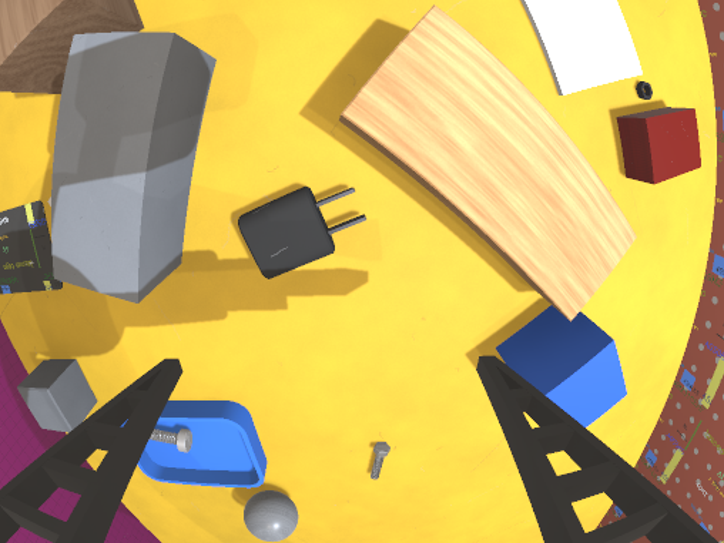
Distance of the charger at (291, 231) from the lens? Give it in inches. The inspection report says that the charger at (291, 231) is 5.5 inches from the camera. 5.5
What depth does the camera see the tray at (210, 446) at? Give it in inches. 7.7
